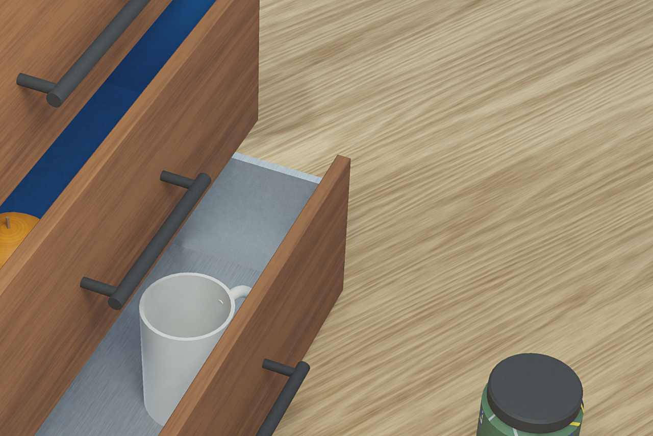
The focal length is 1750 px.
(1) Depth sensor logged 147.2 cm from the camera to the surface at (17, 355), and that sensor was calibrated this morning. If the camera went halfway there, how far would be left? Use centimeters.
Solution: 73.6 cm
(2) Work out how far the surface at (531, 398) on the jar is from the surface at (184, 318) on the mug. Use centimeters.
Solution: 39.7 cm
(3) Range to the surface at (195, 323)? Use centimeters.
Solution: 186.9 cm
